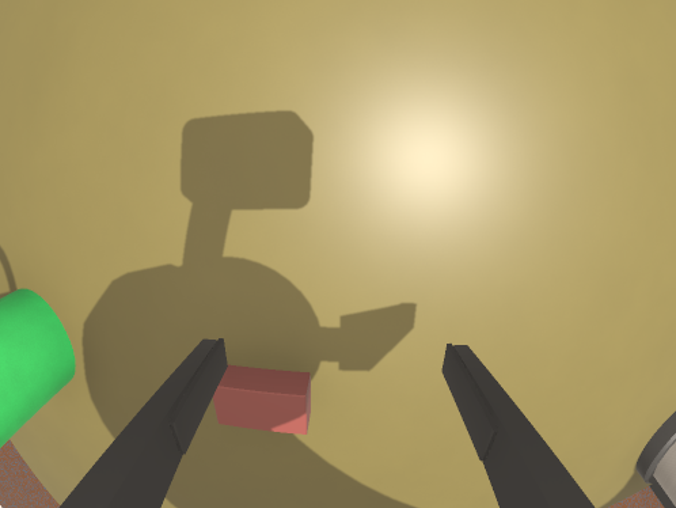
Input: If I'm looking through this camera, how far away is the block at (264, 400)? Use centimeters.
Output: 14
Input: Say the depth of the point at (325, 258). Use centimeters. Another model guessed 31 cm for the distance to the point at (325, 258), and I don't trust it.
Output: 14
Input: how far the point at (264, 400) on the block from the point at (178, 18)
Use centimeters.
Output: 17
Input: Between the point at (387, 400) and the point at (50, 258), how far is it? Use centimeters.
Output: 20
